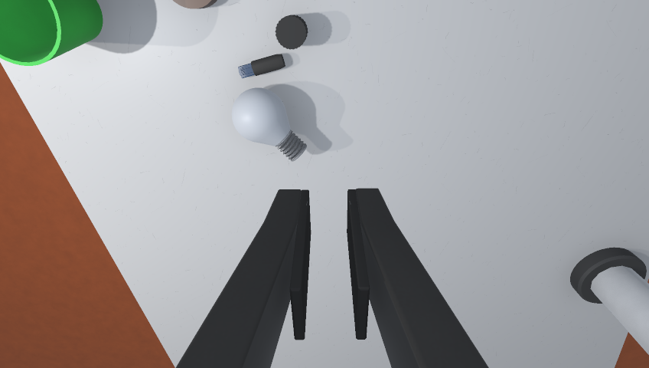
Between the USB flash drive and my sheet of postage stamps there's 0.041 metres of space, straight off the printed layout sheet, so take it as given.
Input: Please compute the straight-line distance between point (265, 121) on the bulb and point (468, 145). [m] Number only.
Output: 0.239
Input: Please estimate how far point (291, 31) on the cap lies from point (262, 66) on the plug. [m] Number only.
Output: 0.051
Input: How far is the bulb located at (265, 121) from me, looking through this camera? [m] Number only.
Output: 0.335
